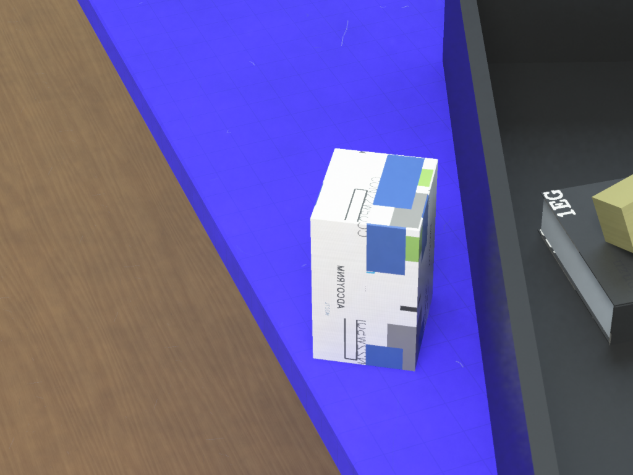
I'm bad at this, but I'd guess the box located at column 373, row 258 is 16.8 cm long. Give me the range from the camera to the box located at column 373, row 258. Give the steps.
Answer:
Actual size ≈ 13.3 cm
Edge pixels: (367, 365), (375, 153)
Size in pixels = √((375 − 367)² + (365 − 153)²) = 212 px
Focal length ≈ 1610 px
Depth = focal length × actual size ÷ size in pixels = 1610 × 13.3 ÷ 212 = 101.0 cm
